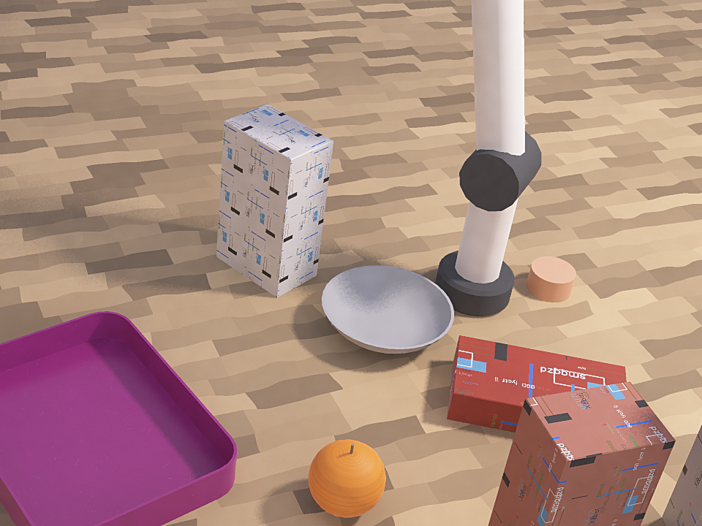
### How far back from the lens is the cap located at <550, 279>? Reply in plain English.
1215 mm or so.

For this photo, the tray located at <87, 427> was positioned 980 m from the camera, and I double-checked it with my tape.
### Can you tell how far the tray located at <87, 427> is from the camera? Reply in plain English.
I think there's been a mix-up: it looks like 983 mm, not 980 m.

